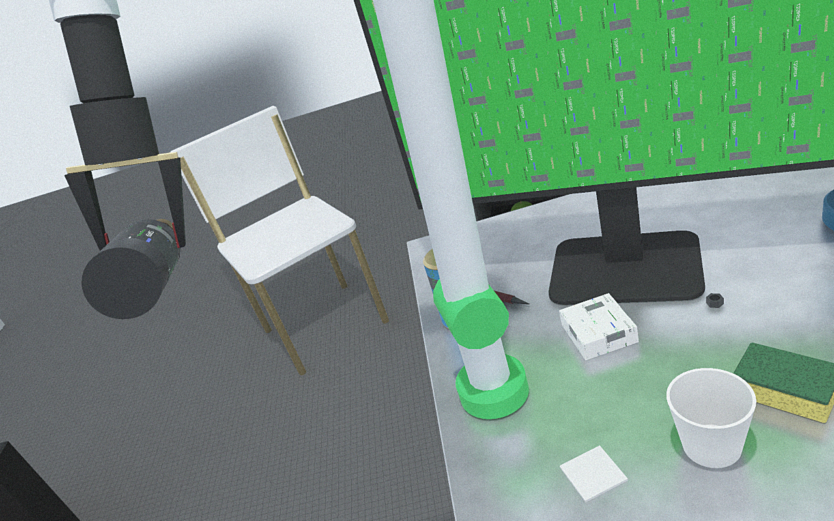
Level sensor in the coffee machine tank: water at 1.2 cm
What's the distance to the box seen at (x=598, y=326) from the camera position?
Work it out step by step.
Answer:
Physical size ~ 8.2 cm
Edges: (569, 336), (627, 316)
Apparent size = sqrt((627 - 569)**2 + (336 - 316)**2) = 61 px
Focal length ~ 630 px
Distance = focal length * physical size / apparent size = 630 * 8.2 / 61 = 84.7 cm
